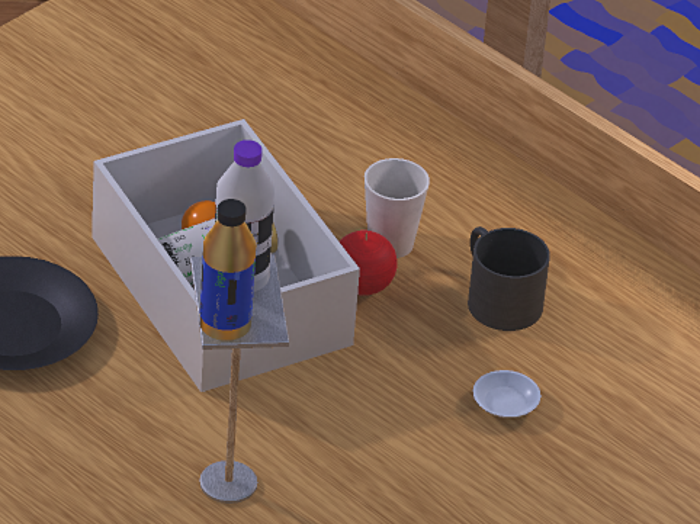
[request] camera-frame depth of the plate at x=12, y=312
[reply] 14.9 feet.
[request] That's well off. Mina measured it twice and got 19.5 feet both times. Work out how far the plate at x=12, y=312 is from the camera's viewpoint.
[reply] 19.5 feet.
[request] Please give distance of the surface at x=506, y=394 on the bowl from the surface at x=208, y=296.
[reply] 2.3 feet.
